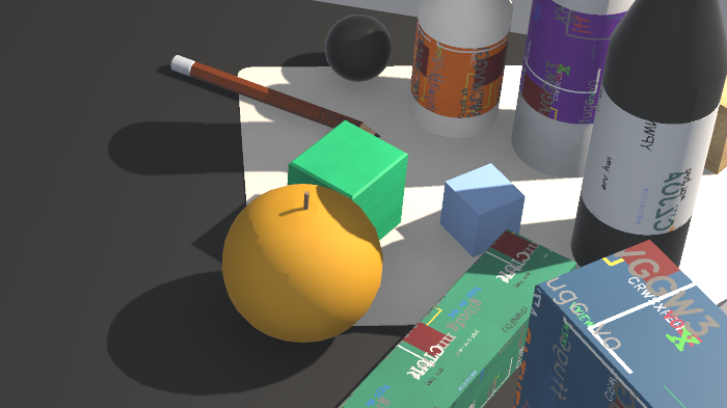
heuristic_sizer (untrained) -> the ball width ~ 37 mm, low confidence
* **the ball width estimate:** 39 mm.
